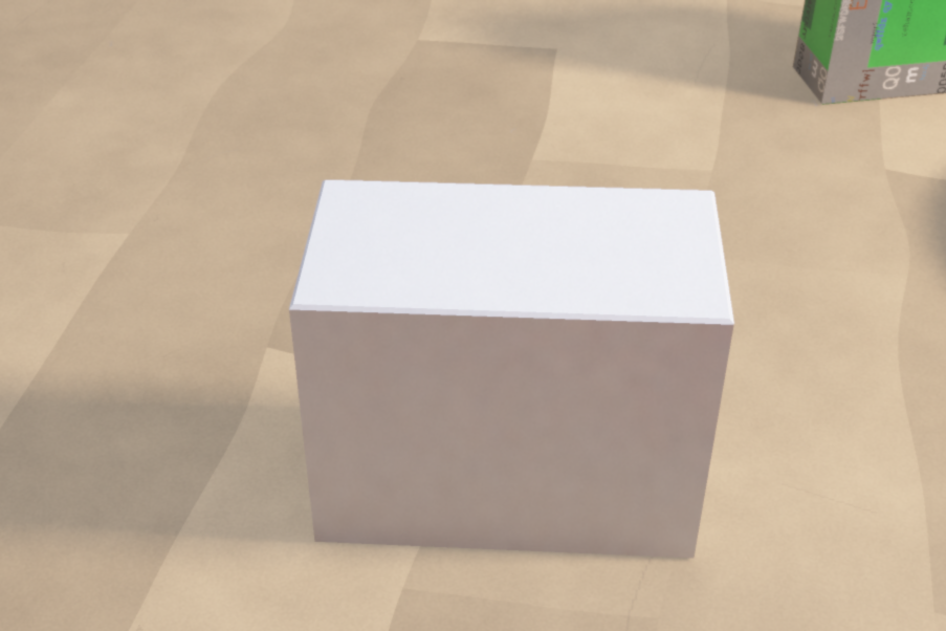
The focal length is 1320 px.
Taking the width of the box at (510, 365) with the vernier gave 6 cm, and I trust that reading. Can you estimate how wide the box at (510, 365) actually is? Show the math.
Real size ~ 6.0 cm (your figure)
So the width is 6.0 cm.
